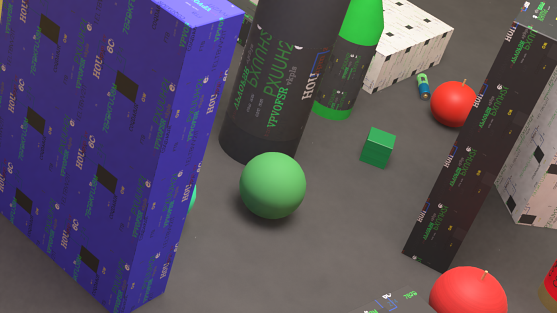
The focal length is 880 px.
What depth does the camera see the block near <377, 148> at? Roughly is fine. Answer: 101 centimetres.
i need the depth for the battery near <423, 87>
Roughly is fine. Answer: 119 centimetres.
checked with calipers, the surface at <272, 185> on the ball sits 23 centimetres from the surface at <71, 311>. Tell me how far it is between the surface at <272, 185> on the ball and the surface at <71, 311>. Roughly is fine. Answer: 23 centimetres.
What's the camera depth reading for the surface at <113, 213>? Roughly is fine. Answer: 69 centimetres.
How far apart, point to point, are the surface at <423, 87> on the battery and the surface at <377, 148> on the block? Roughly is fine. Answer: 22 centimetres.
